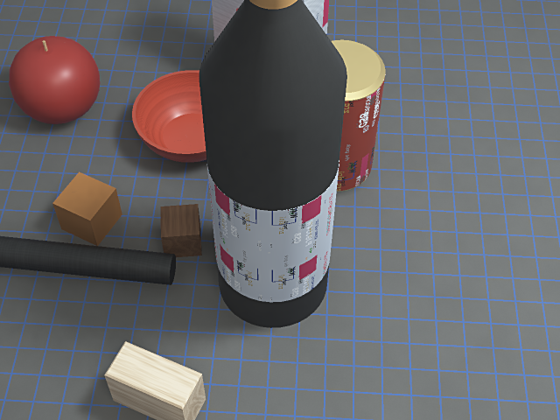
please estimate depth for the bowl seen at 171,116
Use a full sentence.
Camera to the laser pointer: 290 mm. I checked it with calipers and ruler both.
The distance between the lens and the bowl seen at 171,116 is 801 mm.
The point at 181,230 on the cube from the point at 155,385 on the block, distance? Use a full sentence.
Measured in 3D, the distance from the point at 181,230 on the cube to the point at 155,385 on the block is 141 mm.
